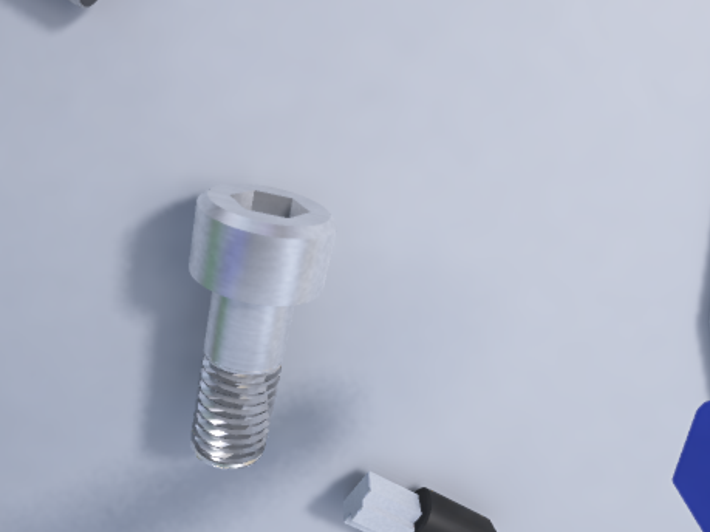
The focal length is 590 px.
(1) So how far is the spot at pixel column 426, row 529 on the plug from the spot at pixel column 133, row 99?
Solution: Around 11.1 centimetres
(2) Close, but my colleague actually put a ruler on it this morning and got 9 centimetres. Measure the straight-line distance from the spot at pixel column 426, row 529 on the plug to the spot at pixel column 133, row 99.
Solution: 9 centimetres
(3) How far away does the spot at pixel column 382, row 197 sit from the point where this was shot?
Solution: Around 9.5 centimetres
